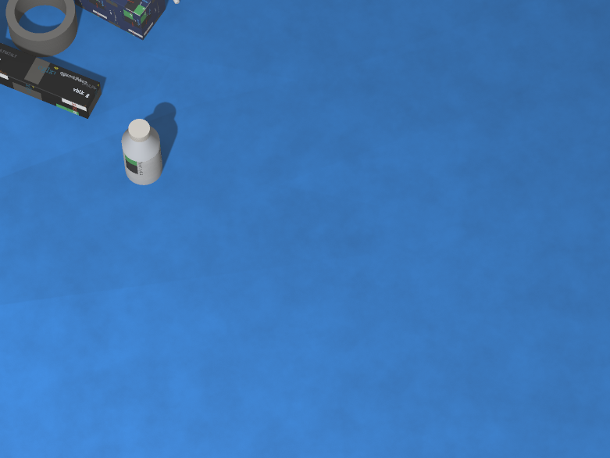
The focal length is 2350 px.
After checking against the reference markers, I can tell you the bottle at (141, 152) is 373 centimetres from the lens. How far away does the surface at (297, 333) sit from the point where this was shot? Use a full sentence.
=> Relative to the camera, the surface at (297, 333) sits at a depth of 371 centimetres.
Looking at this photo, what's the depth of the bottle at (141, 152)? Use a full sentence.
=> The bottle at (141, 152) is at a depth of 373 centimetres.
